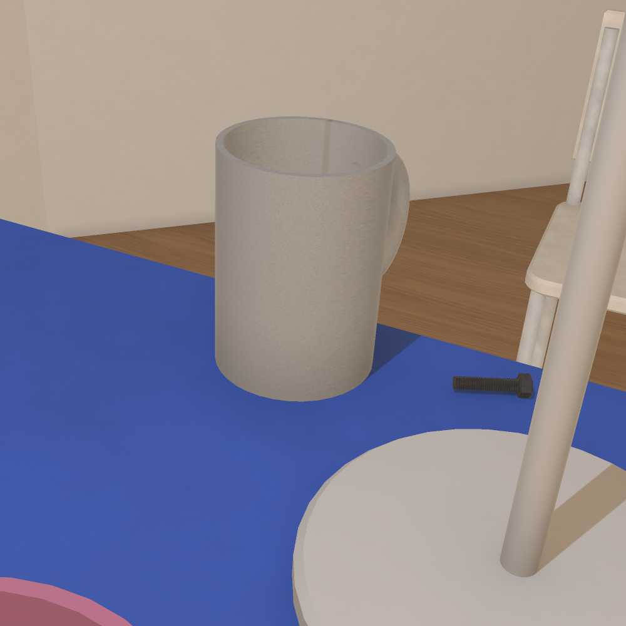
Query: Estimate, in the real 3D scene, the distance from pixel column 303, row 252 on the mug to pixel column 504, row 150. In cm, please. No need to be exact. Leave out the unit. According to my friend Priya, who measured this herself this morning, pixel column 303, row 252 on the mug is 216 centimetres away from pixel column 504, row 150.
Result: 216
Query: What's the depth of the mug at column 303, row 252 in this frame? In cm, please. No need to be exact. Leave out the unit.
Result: 25
